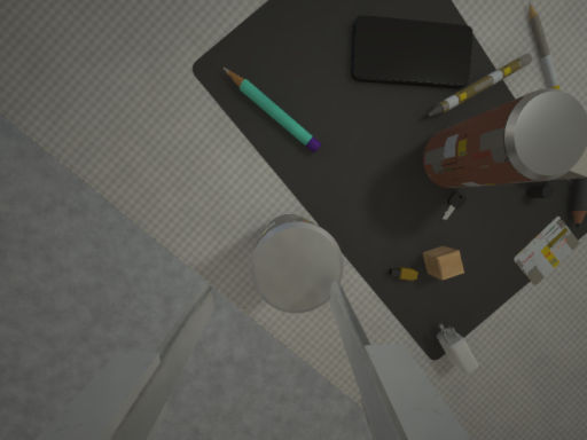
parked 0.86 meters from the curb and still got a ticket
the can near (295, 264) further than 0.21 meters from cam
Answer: no
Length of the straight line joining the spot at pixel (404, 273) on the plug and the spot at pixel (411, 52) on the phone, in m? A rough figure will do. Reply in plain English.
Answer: Just about 0.27 meters.
